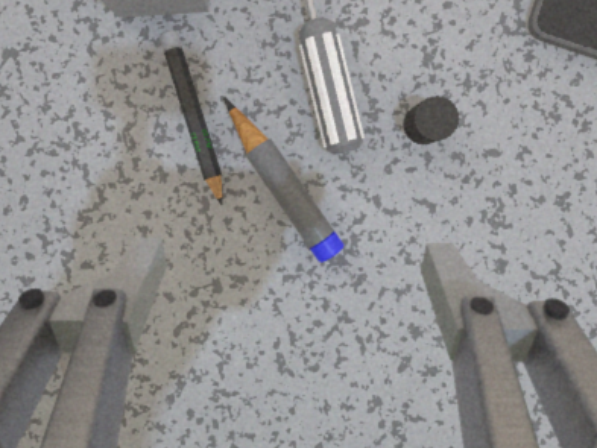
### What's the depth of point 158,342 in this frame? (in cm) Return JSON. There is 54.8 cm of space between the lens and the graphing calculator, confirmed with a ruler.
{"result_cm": 27.3}

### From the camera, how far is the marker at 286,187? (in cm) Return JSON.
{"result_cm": 25}

